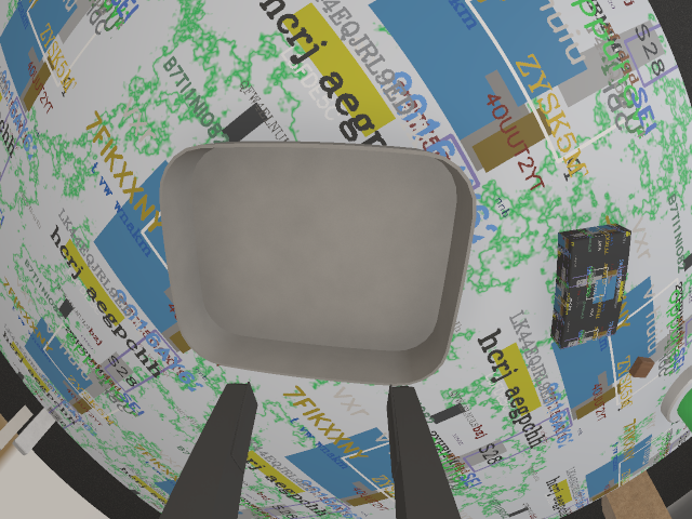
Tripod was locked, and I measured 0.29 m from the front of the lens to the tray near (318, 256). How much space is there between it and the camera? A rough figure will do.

0.29 m

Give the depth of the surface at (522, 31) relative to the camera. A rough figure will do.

approx. 0.21 m

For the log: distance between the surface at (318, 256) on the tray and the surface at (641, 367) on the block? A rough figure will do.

approx. 0.43 m

